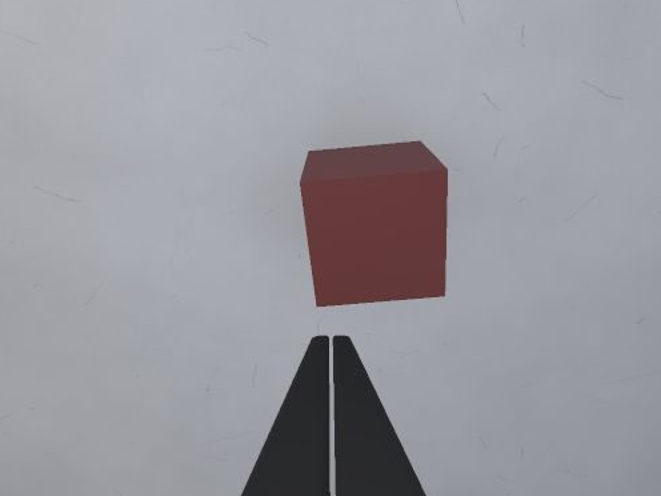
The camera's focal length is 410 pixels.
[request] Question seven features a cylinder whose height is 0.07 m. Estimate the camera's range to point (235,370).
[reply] about 0.183 m
